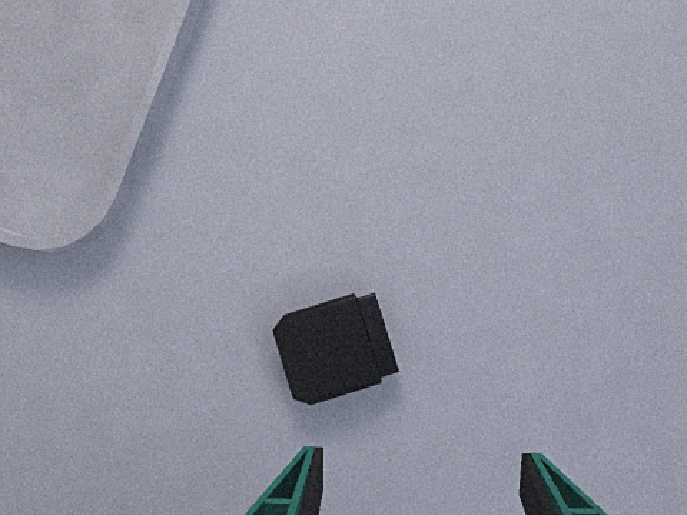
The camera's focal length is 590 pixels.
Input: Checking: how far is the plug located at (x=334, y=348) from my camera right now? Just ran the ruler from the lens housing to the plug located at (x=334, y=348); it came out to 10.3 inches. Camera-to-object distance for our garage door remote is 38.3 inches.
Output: 10.3 inches.
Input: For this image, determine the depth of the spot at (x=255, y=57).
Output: 11.1 inches.
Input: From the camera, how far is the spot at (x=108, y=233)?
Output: 11.1 inches.
